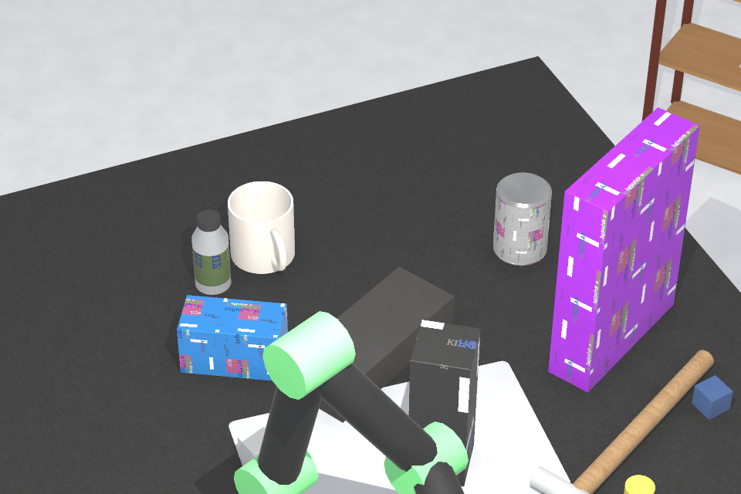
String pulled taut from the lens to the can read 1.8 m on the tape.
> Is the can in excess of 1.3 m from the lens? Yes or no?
Yes
